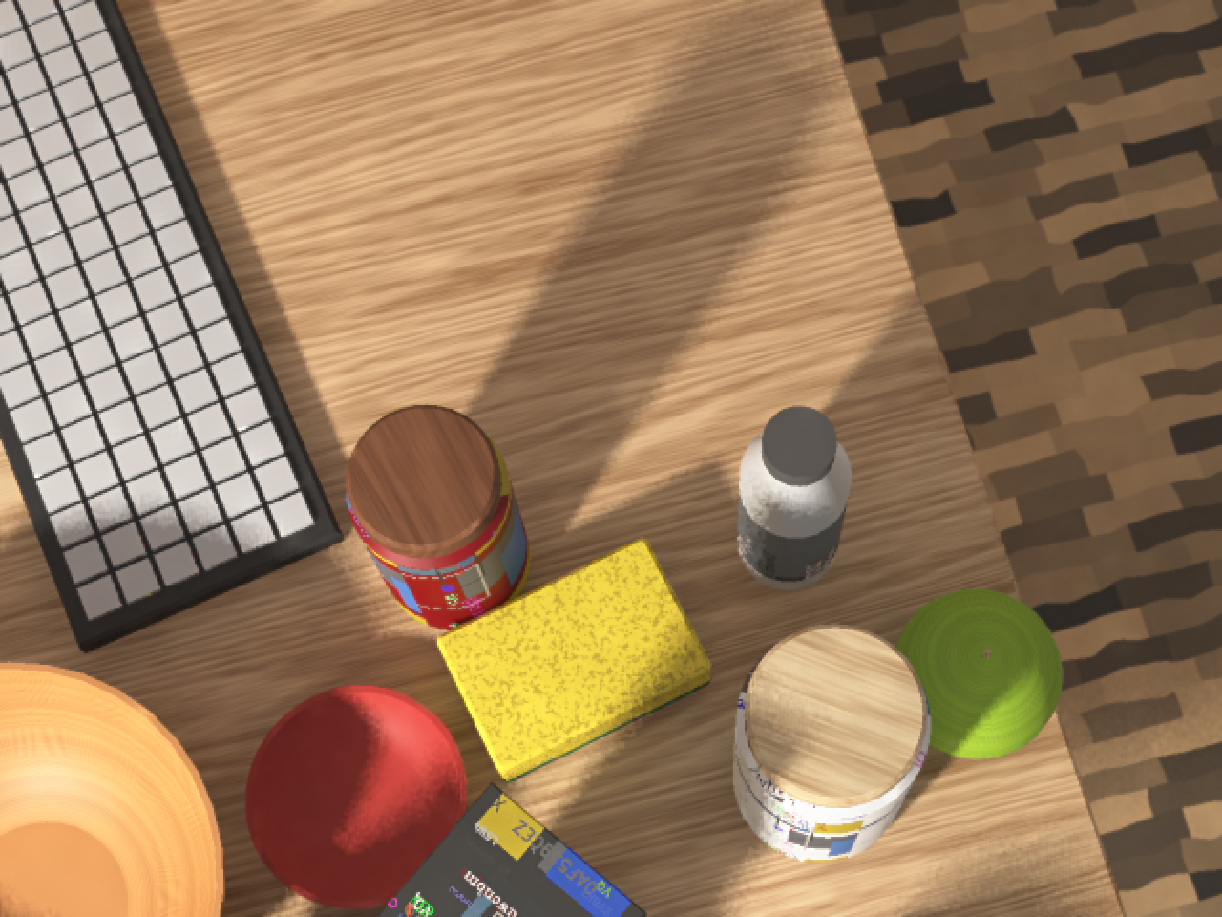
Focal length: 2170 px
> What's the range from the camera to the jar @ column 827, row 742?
Depth: 0.822 m.
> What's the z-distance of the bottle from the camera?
About 0.885 m.
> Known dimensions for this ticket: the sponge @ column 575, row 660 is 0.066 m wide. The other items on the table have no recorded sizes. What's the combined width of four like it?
That comes to 0.264 m.
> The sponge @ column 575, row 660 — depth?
0.875 m.
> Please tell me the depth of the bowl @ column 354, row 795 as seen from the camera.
0.888 m from the camera.
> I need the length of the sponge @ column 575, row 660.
0.095 m end to end.
